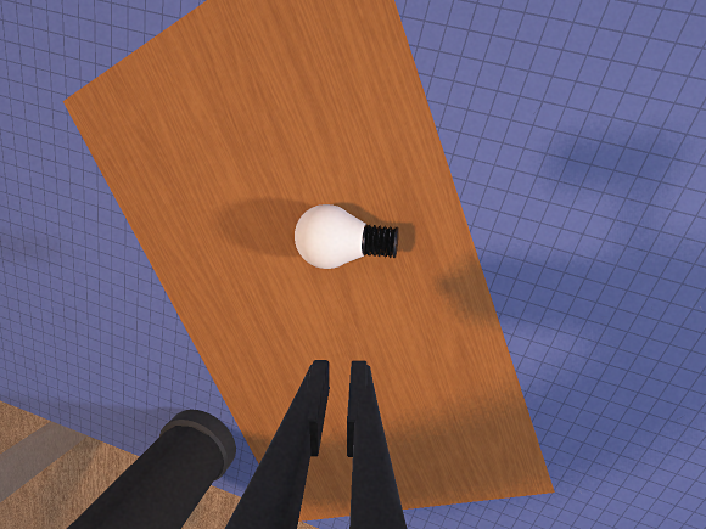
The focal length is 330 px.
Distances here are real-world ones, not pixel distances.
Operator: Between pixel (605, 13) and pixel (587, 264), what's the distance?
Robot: 17cm
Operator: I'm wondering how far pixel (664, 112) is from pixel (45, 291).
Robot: 60.9cm
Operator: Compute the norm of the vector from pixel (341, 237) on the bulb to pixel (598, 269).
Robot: 20.4cm
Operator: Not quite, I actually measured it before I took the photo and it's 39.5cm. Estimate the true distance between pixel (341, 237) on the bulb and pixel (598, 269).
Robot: 39.5cm
